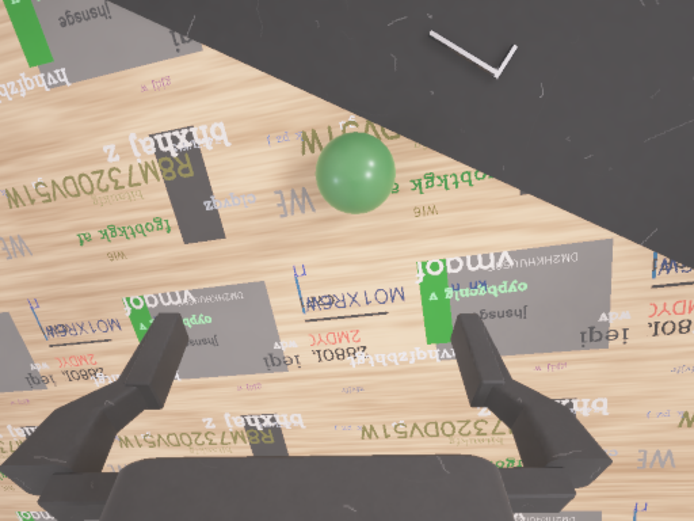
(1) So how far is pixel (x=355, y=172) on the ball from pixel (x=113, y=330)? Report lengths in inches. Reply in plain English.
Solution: Measured in 3D, the distance from pixel (x=355, y=172) on the ball to pixel (x=113, y=330) is 9.1 in.
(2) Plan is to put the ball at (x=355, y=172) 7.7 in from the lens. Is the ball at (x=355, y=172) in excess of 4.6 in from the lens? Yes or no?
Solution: Yes.
